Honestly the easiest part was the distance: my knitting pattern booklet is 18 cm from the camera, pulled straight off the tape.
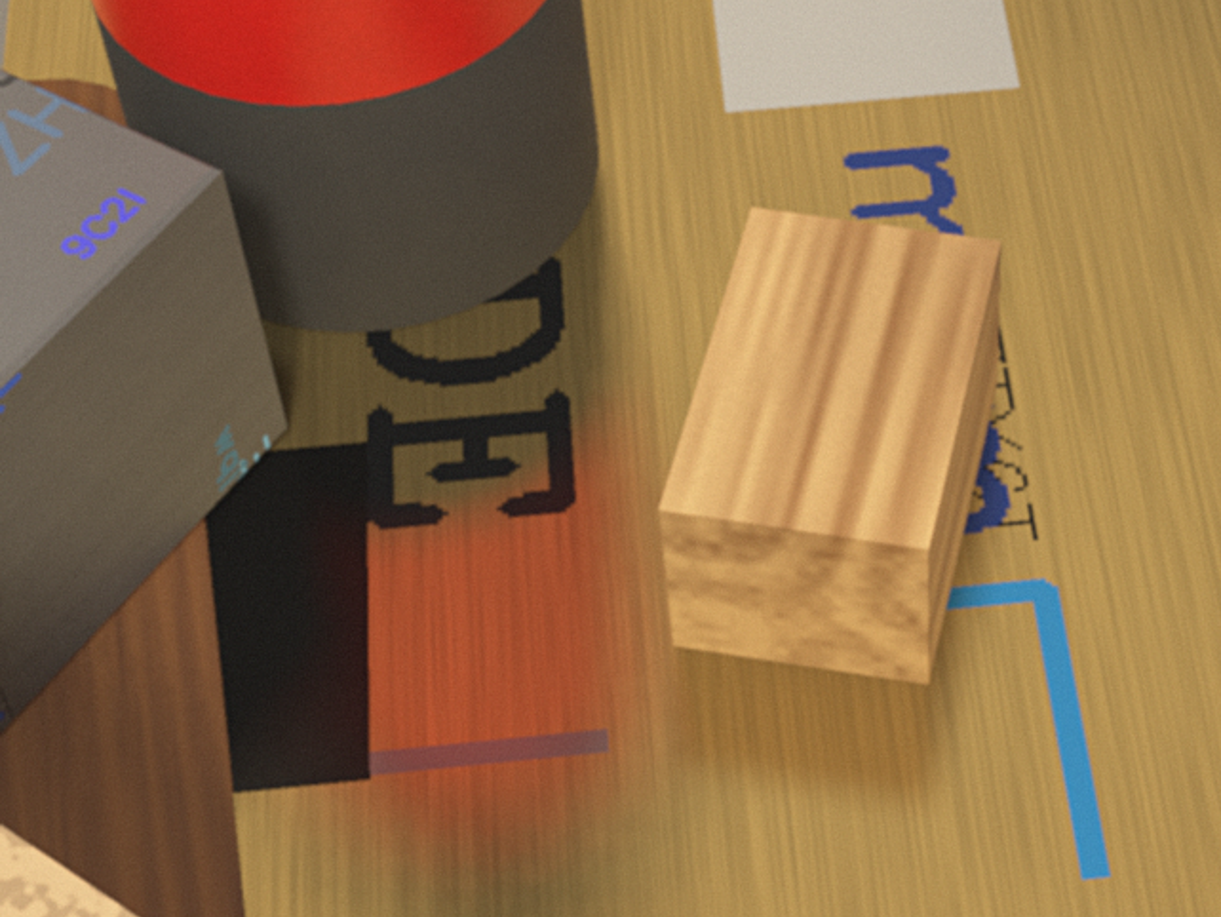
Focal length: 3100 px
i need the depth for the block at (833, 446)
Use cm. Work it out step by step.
Real span ≈ 3.6 cm
Edge pixels: (689, 409), (975, 474)
Span in pixels = √((975 - 689)² + (474 - 409)²) = 293 px
Distance from the camera = focal length × real span / span in pixels = 3100 × 3.6 / 293 = 38.1 cm
